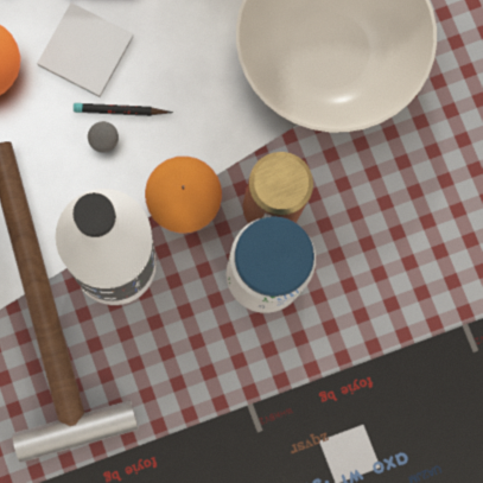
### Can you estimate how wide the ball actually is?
Width-wise, the ball comes in at 2.7 cm.

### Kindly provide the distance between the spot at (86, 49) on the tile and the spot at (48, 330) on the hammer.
As the crow flies, the spot at (86, 49) on the tile to the spot at (48, 330) on the hammer is 26.7 cm.

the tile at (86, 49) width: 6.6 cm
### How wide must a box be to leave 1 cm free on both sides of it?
That comes to 8.6 cm.

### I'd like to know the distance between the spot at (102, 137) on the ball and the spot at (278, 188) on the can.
The Euclidean distance from the spot at (102, 137) on the ball to the spot at (278, 188) on the can measures 19 cm.

